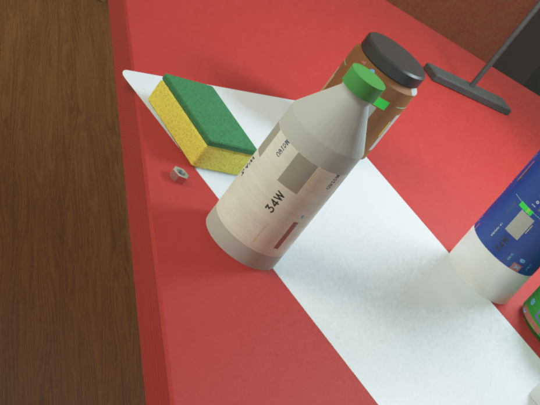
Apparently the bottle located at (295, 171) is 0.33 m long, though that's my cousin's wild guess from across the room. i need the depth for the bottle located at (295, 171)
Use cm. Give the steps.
Physical size: about 17.6 cm
Edges: (228, 254), (372, 72)
Size in pixels = sqrt((372 - 228)^2 + (254 - 72)^2) = 232 px
Focal length: about 1230 px
Depth = focal length * physical size / size in pixels = 1230 * 17.6 / 232 = 93.3 cm
